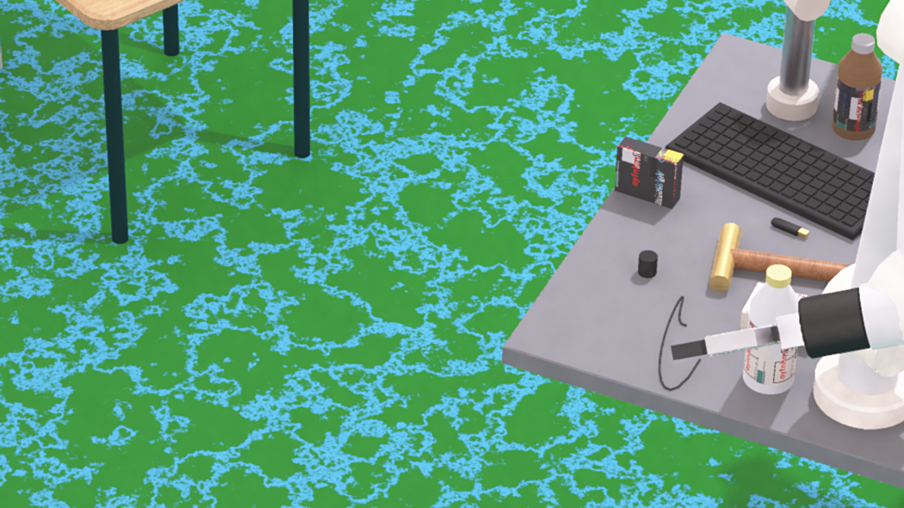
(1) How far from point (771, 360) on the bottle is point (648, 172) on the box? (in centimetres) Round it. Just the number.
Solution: 41
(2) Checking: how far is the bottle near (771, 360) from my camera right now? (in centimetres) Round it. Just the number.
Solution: 420
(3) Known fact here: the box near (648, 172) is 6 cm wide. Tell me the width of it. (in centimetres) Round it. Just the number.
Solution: 6
